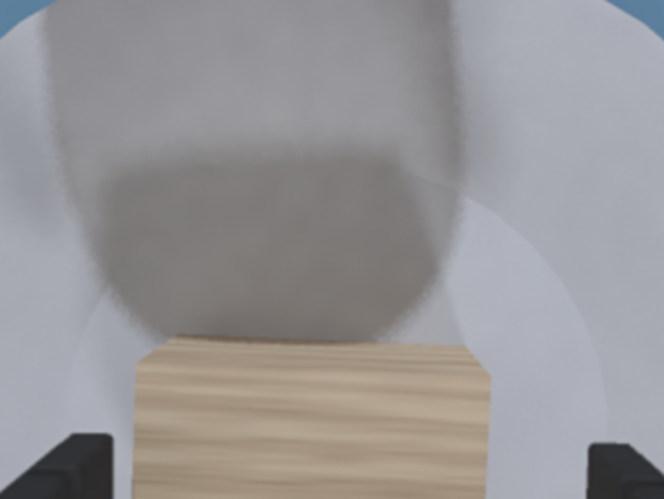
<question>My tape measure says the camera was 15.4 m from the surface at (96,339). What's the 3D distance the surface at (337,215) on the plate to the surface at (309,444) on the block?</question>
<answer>5.1 cm</answer>
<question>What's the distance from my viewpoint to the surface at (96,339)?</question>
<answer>That 15.4 m doesn't fit this picture. I'd estimate 15.4 cm.</answer>
